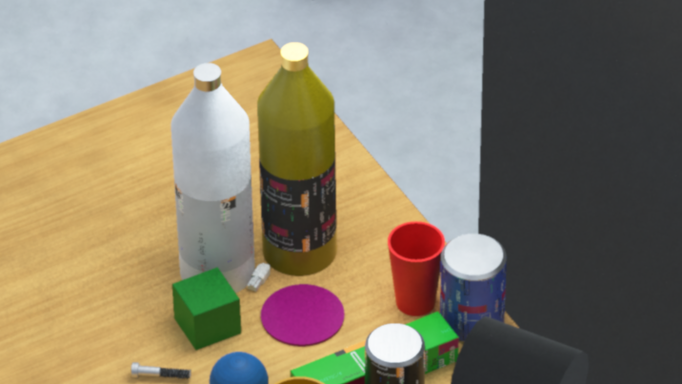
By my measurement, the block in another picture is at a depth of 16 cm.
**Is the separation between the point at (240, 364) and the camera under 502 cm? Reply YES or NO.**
YES

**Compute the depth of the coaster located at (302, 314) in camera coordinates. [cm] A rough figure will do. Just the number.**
380

